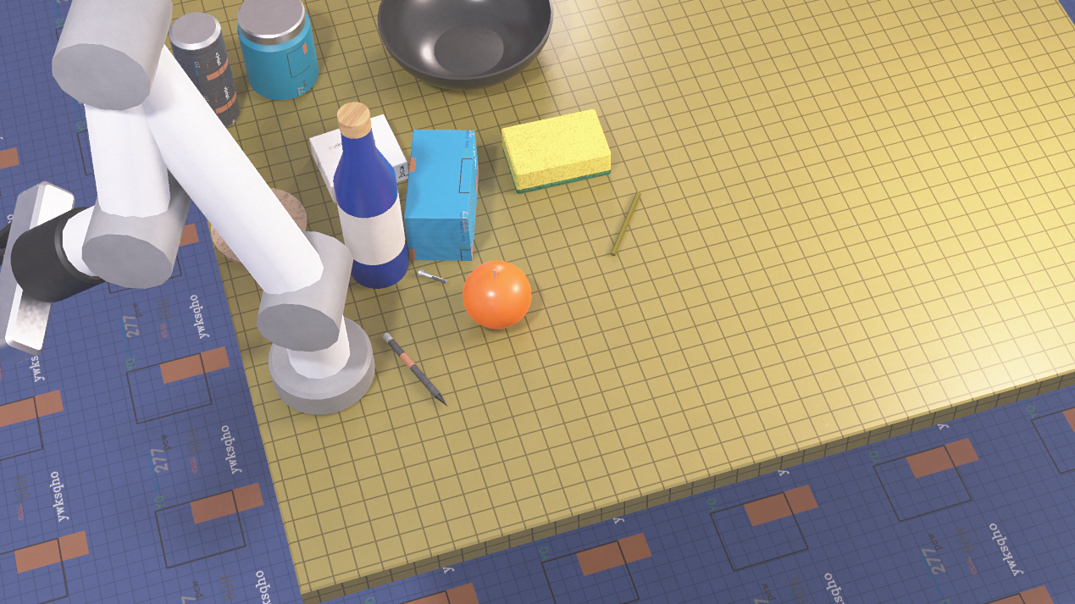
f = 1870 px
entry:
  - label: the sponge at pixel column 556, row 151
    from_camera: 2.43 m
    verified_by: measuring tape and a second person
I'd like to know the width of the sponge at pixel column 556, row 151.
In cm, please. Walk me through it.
Distance from the camera ≈ 243.0 cm (given)
Opposite edges: (549, 118), (564, 184)
Span in the image = sqrt((564 - 549)^2 + (184 - 118)^2) = 68 px
True span = distance from the camera * span in the image / focal length = 243.0 * 68 / 1870 = 8.8 cm
